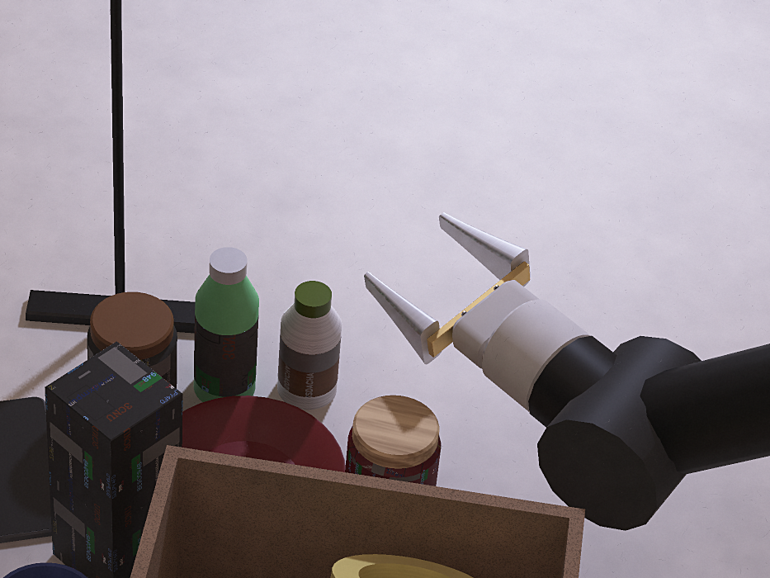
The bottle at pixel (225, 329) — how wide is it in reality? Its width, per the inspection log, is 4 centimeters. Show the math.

Actual span = 4.0 cm (given)
No estimate is needed, so the answer is 4.0 cm.
